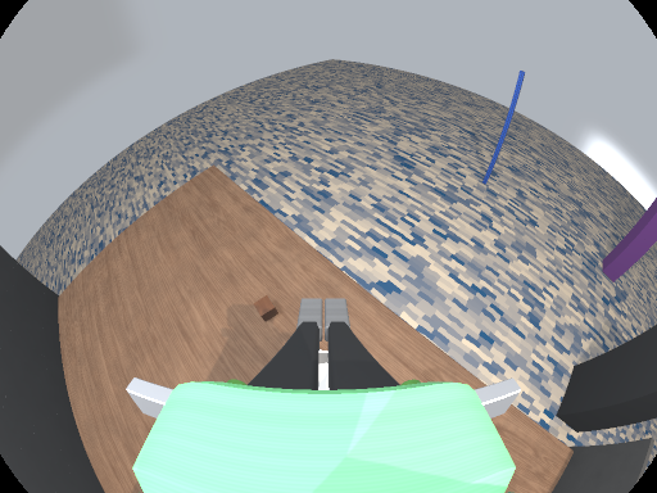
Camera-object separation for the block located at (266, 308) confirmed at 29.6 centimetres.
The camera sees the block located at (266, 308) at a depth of 29.6 centimetres.
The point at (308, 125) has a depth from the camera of 165.4 centimetres.
